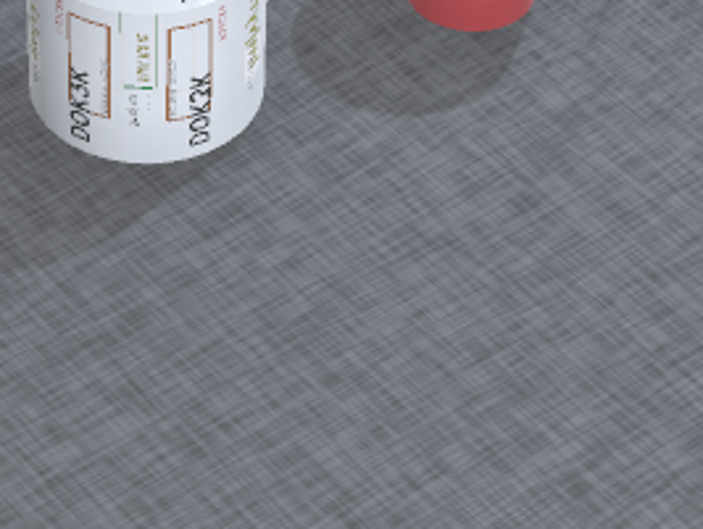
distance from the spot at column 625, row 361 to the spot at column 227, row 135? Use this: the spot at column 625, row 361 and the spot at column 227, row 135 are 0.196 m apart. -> 0.196 m
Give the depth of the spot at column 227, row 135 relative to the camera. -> about 1.461 m
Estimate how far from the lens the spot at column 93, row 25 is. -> about 1.404 m
